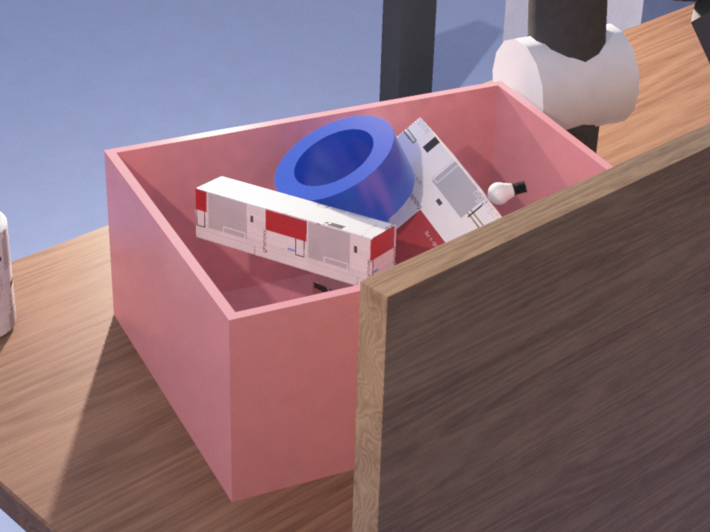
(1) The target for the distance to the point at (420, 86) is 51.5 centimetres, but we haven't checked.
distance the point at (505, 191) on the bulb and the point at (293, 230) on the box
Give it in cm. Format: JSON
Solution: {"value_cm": 21.8}
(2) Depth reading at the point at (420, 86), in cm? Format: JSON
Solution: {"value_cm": 327}
